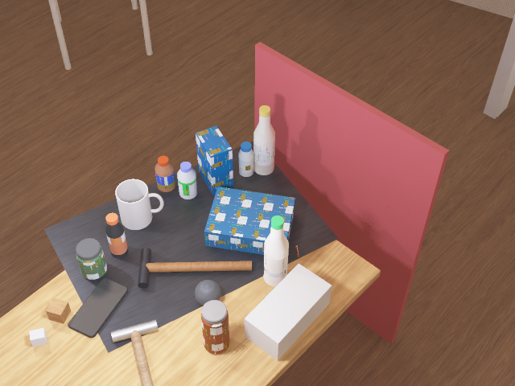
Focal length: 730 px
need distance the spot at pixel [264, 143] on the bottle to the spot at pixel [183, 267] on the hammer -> roughly 1.4 feet
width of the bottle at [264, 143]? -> I'd put it at 0.2 feet.
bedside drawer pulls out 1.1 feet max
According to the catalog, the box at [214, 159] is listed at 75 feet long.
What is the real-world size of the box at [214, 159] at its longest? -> I think there's been a mix-up: it looks like 0.5 feet, not 75 feet.
